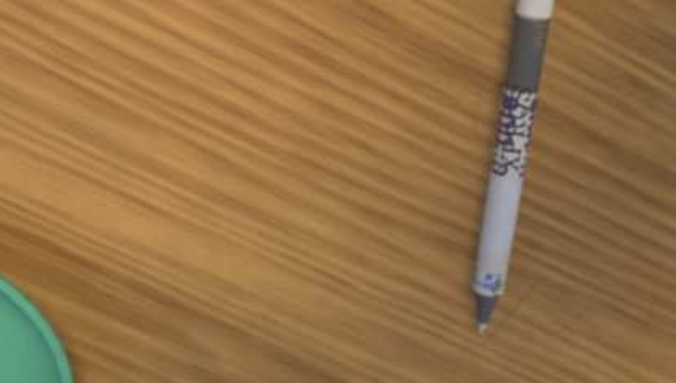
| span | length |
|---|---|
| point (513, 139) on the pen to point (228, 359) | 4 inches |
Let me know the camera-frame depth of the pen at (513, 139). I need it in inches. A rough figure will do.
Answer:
8 inches
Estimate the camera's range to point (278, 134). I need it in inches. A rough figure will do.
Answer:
9 inches
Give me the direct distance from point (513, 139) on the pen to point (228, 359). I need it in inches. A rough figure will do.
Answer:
4 inches
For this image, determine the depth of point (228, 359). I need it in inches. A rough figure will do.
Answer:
10 inches
